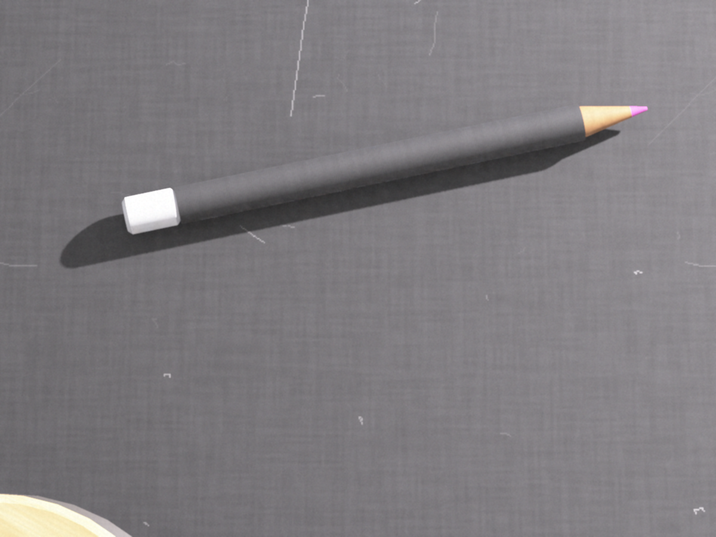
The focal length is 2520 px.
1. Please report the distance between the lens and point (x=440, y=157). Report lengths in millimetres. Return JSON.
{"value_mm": 642}
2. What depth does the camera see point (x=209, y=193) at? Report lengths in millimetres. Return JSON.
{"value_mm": 639}
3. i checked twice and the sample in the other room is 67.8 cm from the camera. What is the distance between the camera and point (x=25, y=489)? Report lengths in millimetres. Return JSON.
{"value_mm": 628}
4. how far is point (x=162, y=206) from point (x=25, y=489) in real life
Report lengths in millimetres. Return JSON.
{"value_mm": 79}
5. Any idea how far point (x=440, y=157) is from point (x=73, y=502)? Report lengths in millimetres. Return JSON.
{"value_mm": 127}
